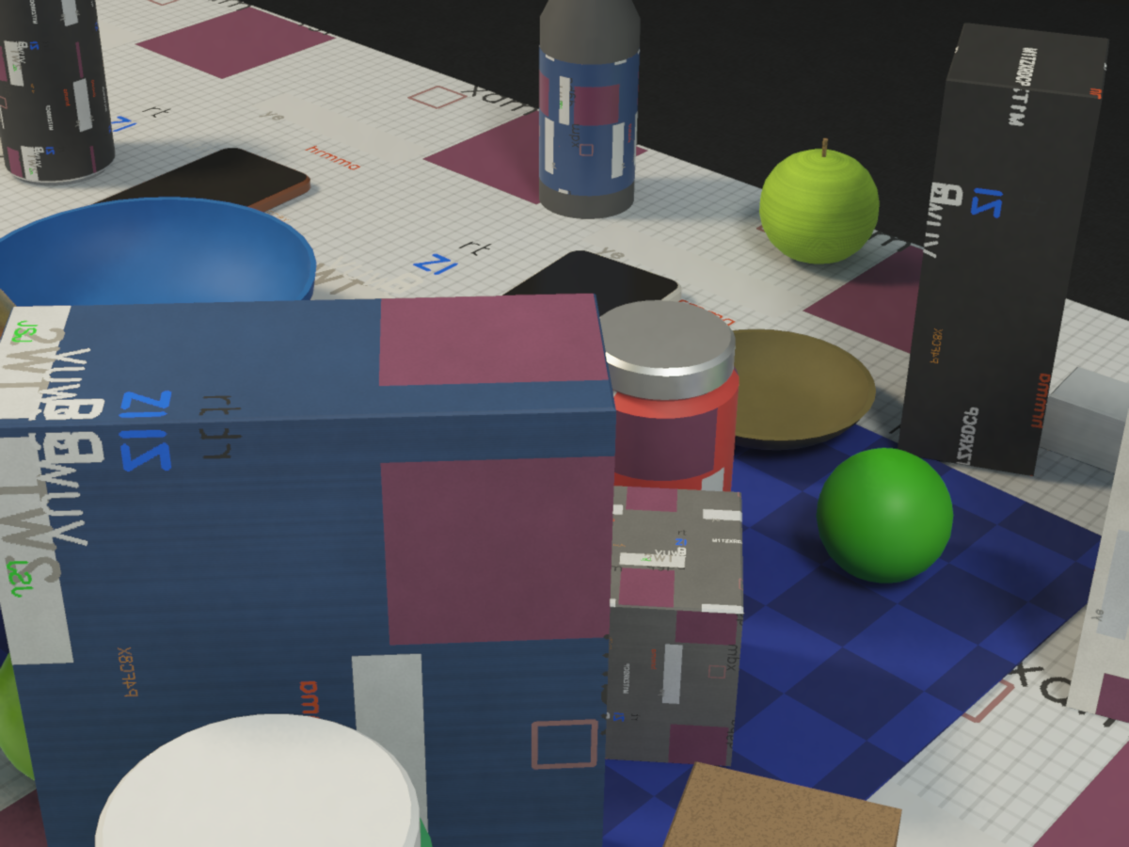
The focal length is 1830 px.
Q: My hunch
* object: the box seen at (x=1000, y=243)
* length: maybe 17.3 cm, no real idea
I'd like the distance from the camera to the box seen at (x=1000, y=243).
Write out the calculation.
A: Real size ≈ 19.9 cm
Opposite edges: (962, 464), (1033, 30)
Size in the image = √((1033 - 962)² + (464 - 30)²) = 440 px
Distance from the camera = focal length × real size / size in the image = 1830 × 19.9 / 440 = 82.8 cm
